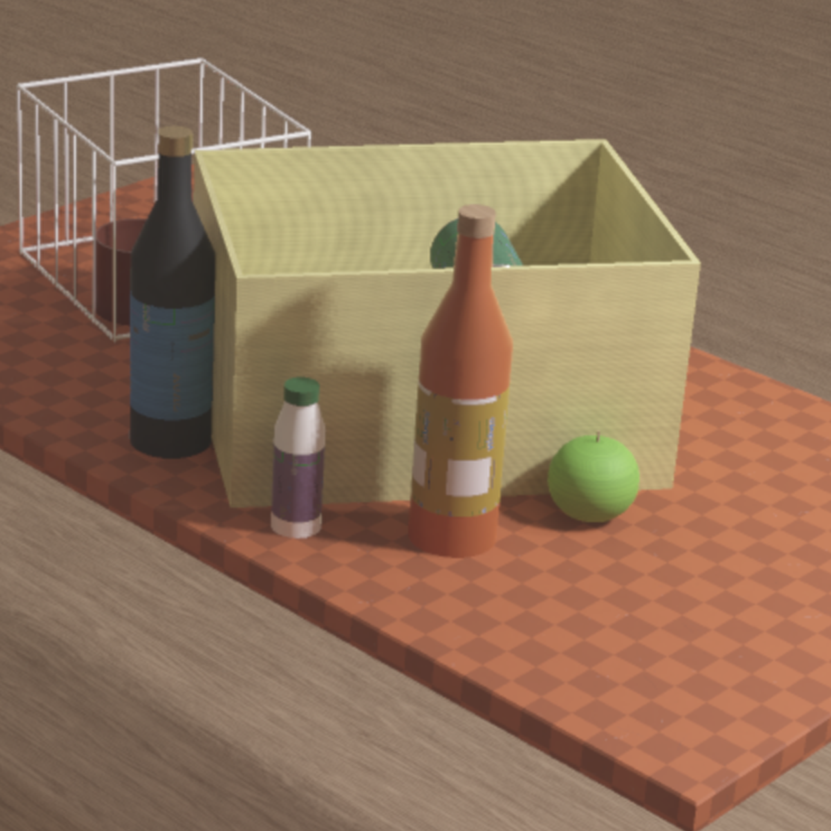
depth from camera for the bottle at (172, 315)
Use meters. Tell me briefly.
Looks like 2.11 m.

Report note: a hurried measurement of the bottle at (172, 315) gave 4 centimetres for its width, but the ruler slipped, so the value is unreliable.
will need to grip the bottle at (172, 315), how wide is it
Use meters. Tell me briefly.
roughly 0.07 m

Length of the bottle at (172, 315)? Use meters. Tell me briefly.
Somewhere around 0.31 m.

